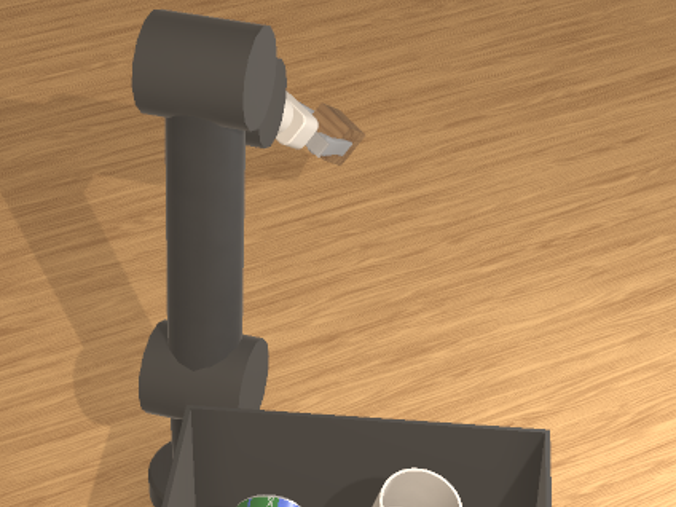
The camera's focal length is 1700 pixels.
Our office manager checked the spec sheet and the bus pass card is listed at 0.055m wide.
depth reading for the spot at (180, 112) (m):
1.68
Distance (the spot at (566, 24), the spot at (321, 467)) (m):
1.37
